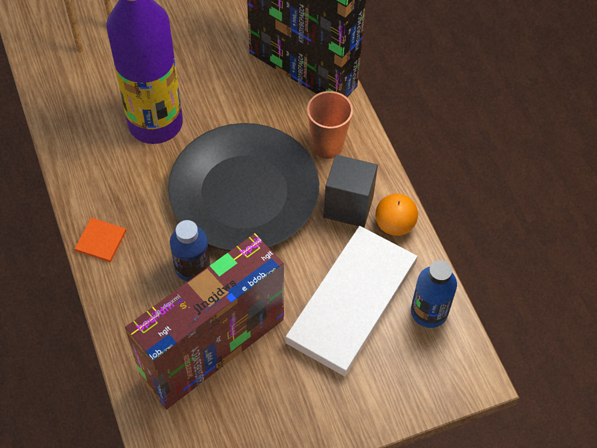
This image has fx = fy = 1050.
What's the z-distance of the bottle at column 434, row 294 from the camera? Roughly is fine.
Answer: 1.4 m
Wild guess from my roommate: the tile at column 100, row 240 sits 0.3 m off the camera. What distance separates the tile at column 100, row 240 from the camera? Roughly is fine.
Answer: 1.6 m
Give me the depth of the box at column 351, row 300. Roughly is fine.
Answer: 1.5 m
